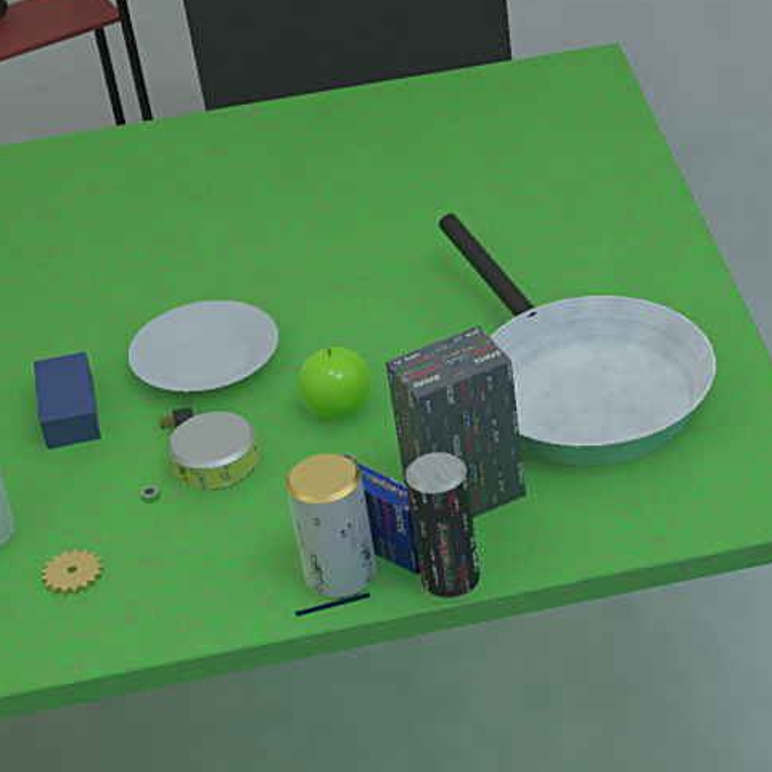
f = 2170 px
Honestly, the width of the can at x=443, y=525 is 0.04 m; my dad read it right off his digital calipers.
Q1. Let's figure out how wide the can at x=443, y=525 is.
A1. 0.04 m.

